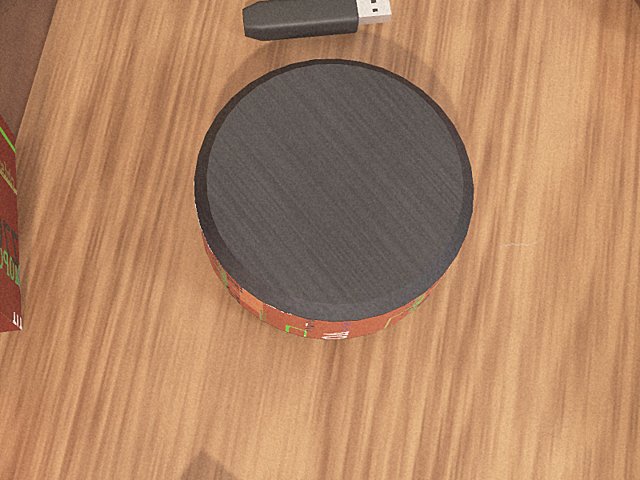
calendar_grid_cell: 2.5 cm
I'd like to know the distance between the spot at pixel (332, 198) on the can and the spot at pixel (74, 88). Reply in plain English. A straight line from the spot at pixel (332, 198) on the can to the spot at pixel (74, 88) would be 10.7 cm long.
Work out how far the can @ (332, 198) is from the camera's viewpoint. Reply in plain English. The distance between the lens and the can @ (332, 198) is 27.4 cm.
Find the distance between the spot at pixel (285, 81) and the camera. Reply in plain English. In camera coordinates, the spot at pixel (285, 81) has a depth of 28.5 cm.
